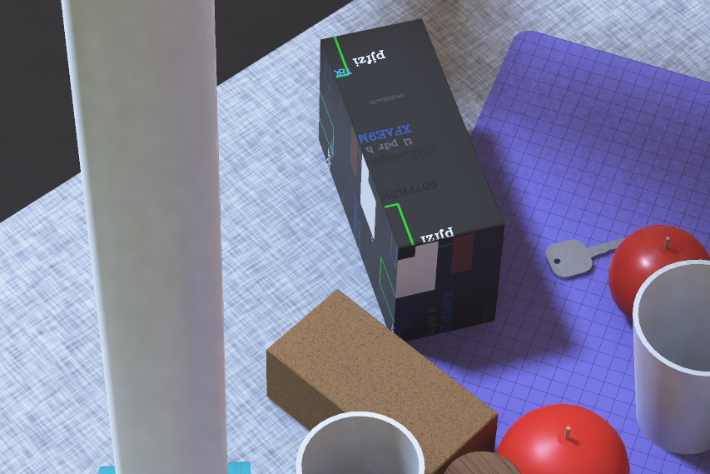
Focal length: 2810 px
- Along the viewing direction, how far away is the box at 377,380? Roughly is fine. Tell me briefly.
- Relative to the camera, the box at 377,380 sits at a depth of 159cm.
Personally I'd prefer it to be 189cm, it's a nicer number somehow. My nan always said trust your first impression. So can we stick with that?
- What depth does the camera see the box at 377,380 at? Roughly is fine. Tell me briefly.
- The camera sees the box at 377,380 at a depth of 159cm.
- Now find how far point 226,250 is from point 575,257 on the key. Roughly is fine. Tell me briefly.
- Measured point to point, point 575,257 on the key and point 226,250 are 21cm apart.
